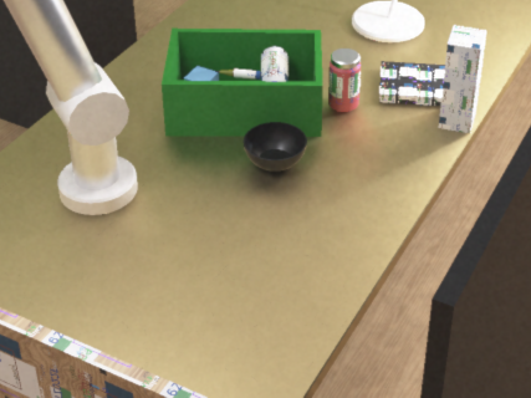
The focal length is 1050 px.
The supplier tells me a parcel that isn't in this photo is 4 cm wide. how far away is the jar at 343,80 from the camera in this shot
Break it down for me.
True size ≈ 6.1 cm
Endpoints: (328, 80), (360, 80)
Size in pixels = 360 − 328 = 32 px
Depth = focal length × true size ÷ size in pixels = 1050 × 6.1 ÷ 32 = 200.2 cm
